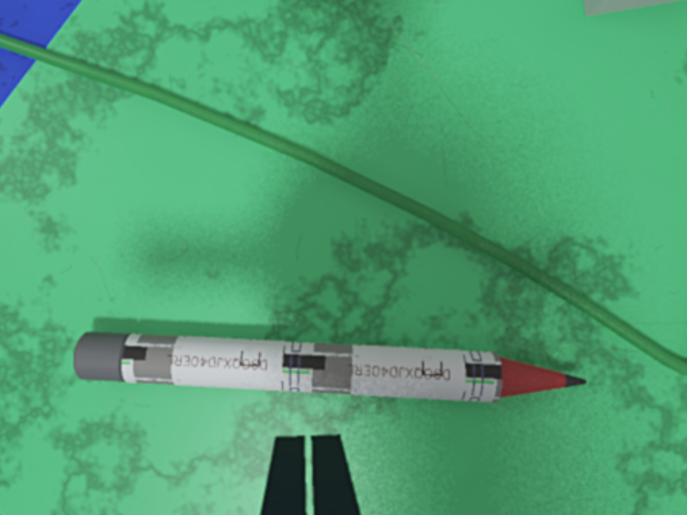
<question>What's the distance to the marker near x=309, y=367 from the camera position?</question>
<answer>16.5 centimeters</answer>
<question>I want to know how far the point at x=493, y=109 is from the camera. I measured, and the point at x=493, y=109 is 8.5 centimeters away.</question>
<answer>8.5 centimeters</answer>
